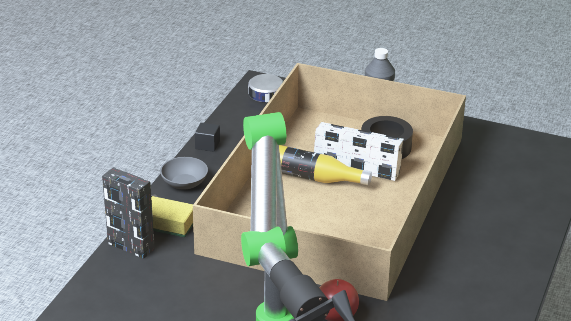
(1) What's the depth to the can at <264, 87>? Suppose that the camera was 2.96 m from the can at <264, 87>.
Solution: 2.96 m
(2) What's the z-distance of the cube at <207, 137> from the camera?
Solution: 2.77 m
